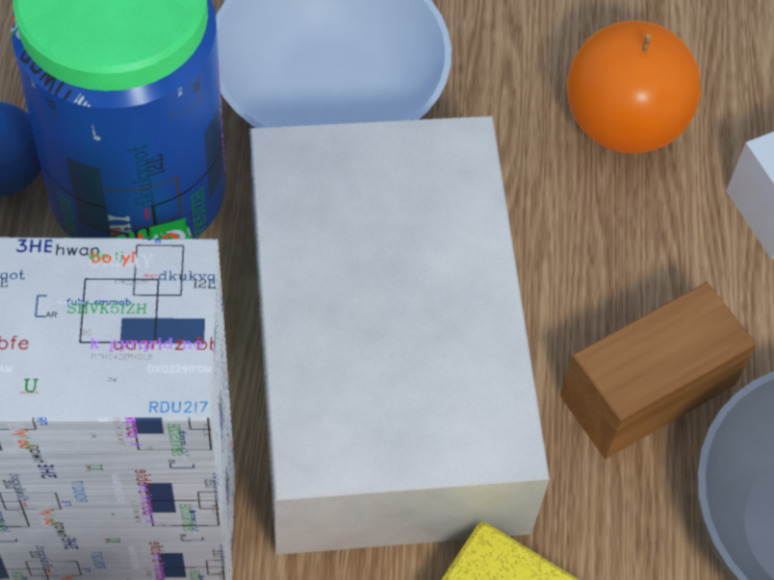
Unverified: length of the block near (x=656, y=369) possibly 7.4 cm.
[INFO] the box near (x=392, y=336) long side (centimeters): 17.9
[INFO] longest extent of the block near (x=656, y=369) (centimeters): 8
